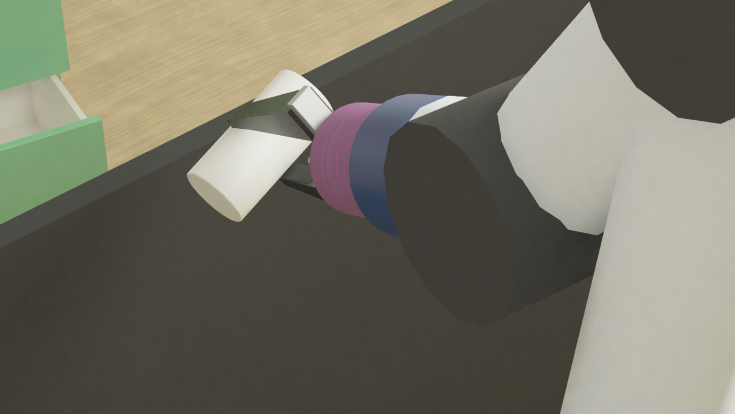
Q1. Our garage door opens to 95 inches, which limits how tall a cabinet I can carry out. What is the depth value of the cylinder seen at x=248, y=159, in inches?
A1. 38.4

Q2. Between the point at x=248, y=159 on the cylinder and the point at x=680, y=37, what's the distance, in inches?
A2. 17.8

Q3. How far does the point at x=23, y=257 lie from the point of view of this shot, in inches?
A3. 42.9

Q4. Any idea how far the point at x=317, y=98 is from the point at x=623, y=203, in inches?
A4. 10.8

